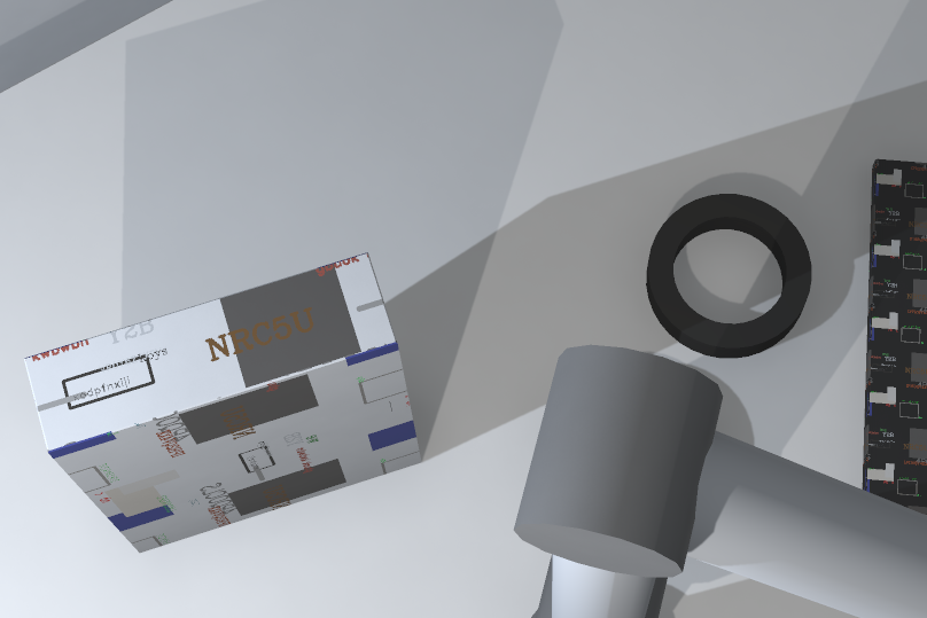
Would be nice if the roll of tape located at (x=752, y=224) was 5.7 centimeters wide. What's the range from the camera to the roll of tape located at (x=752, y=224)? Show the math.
True span ≈ 10.9 cm
Opposite edges: (648, 260), (809, 292)
Span in pixels = √((809 − 648)² + (292 − 260)²) = 164 px
Focal length ≈ 2000 px
Distance = focal length × true span ÷ span in pixels = 2000 × 10.9 ÷ 164 = 132.9 cm
